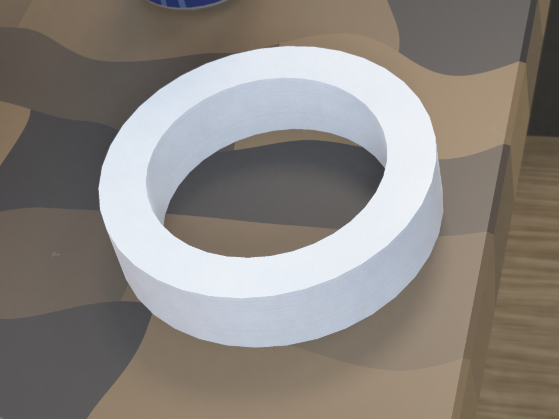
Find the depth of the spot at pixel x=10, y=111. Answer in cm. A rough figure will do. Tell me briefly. Estimated at 55 centimeters.
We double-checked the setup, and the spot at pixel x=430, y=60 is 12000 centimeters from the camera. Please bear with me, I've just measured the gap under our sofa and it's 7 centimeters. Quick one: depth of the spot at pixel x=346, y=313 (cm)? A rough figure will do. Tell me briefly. About 45 centimeters.
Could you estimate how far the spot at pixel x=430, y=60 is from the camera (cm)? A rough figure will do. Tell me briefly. That 12000 centimeters doesn't fit this picture. I'd estimate 53 centimeters.
